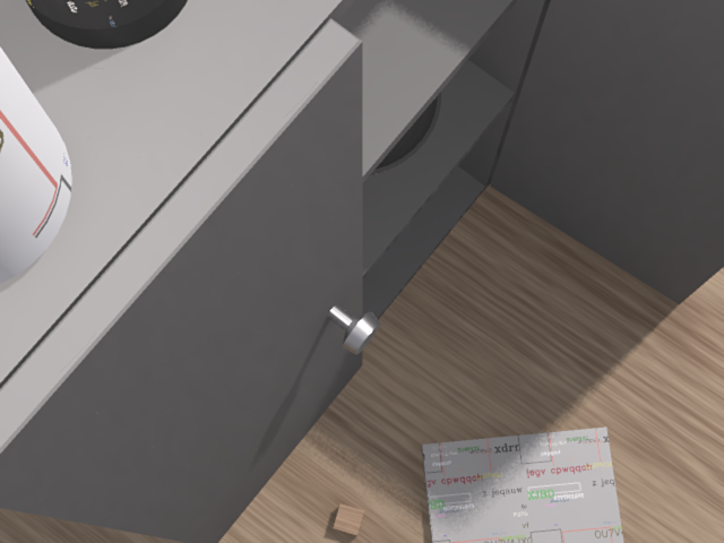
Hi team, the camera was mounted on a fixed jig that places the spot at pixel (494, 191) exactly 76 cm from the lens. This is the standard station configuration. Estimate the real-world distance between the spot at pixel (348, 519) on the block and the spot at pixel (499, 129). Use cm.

around 25.1 cm

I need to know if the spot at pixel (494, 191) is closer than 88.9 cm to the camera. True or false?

true

